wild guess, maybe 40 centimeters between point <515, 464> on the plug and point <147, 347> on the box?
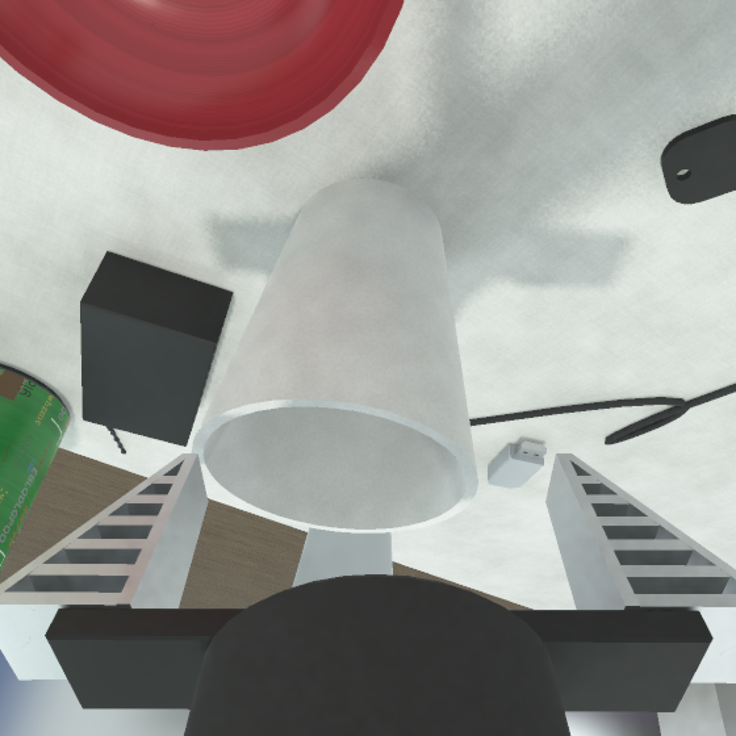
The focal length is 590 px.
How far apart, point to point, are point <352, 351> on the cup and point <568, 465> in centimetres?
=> 5.6 cm
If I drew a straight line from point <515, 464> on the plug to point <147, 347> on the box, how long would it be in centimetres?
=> 19.4 cm
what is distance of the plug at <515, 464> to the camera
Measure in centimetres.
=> 31.5 cm
